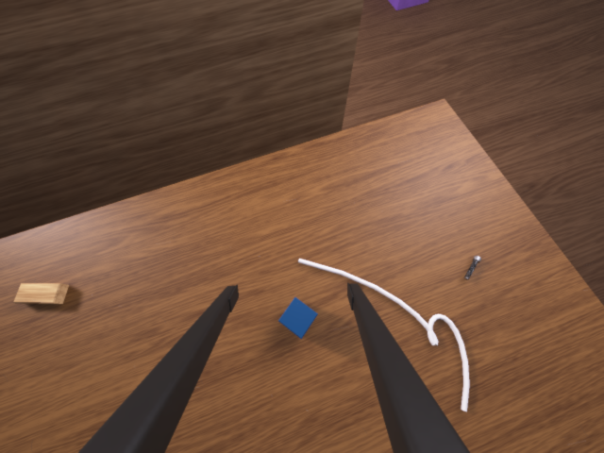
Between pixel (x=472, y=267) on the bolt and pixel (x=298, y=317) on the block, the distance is 20 centimetres.
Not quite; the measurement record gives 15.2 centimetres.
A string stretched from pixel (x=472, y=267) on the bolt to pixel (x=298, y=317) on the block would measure 15.2 centimetres.
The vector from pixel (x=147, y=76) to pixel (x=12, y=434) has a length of 41.1 centimetres.
